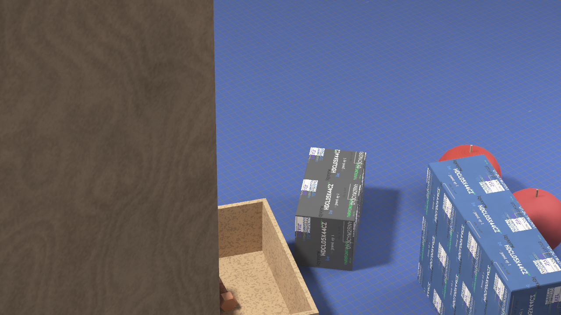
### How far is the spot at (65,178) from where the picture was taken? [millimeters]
710 millimetres

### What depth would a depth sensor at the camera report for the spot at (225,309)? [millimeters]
1440 millimetres

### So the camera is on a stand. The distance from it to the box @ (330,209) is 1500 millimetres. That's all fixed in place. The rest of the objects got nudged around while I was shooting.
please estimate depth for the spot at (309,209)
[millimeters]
1499 millimetres

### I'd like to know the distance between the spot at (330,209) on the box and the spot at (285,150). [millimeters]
240 millimetres

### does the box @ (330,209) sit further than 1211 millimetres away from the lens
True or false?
True

